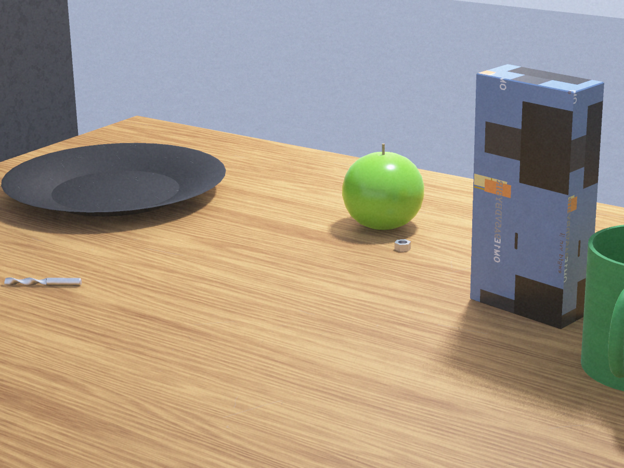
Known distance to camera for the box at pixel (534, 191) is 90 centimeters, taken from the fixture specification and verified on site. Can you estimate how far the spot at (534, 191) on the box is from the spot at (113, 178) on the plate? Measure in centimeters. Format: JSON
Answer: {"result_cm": 47}
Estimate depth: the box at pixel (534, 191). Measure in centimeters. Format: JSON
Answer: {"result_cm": 90}
